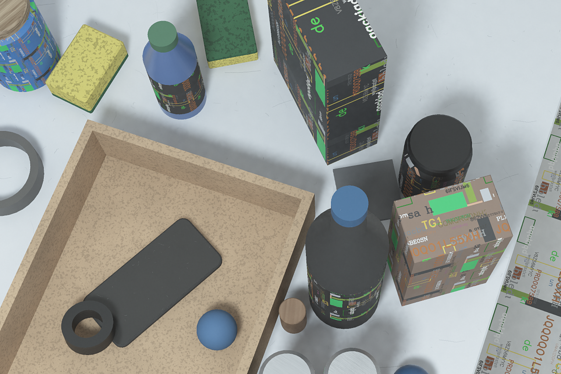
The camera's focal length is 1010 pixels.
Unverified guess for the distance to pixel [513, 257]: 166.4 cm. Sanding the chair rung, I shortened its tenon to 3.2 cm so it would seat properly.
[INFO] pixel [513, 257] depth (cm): 198.1
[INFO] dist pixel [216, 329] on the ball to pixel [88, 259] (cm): 17.8
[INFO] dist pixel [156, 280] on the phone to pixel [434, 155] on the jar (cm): 32.8
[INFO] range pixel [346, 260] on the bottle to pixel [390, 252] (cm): 18.7
